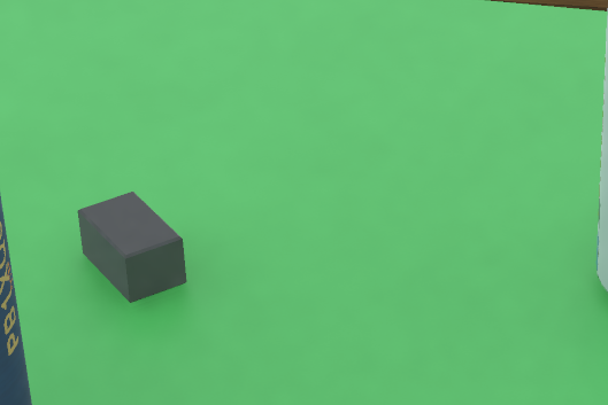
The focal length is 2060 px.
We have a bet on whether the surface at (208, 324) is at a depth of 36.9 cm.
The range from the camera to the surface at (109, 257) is 73.6 cm.
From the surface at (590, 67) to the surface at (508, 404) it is 23.5 cm.
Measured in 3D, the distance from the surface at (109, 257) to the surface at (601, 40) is 26.3 cm.
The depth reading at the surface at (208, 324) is 72 cm.
